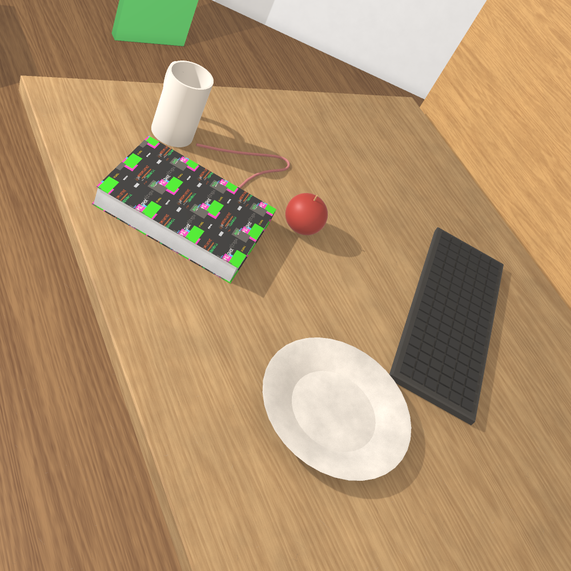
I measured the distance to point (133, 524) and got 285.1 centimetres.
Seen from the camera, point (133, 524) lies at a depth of 285.1 centimetres.
